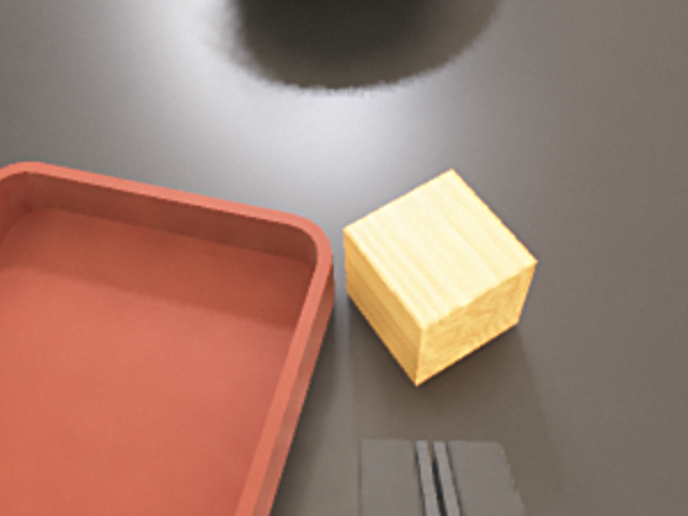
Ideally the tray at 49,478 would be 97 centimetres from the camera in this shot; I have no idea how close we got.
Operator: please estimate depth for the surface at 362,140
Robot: About 42.9 centimetres.
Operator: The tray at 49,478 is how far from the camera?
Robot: About 33.6 centimetres.
